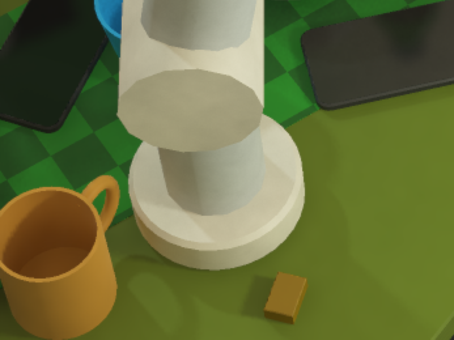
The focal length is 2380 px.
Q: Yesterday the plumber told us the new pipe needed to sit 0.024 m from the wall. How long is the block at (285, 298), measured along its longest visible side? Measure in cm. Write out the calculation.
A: Distance from the camera: about 170.7 cm
Opposite edges: (277, 319), (294, 275)
Apparent size = sqrt((294 - 277)^2 + (319 - 275)^2) = 47 px
Real size = distance from the camera * apparent size / focal length = 170.7 * 47 / 2380 = 3.4 cm
